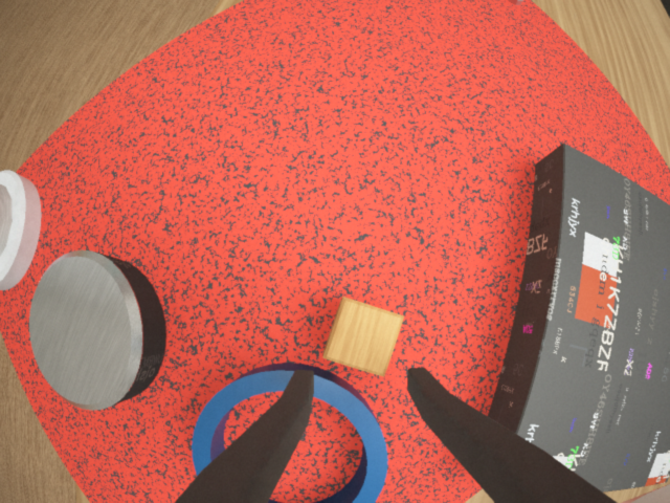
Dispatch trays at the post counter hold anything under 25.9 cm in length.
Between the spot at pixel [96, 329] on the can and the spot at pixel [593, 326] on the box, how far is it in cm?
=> 25.2 cm
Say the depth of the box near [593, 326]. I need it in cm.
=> 14.2 cm
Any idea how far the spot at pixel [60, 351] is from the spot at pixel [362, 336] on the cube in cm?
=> 15.7 cm
